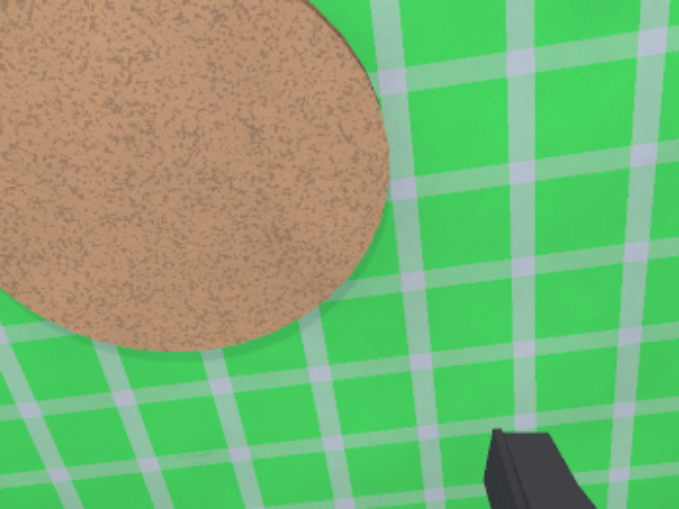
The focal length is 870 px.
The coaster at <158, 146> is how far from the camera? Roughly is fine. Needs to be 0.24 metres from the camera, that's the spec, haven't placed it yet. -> 0.19 metres
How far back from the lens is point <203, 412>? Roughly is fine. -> 0.24 metres
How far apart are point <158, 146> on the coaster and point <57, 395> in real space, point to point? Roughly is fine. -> 0.09 metres
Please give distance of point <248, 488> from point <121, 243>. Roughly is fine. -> 0.1 metres
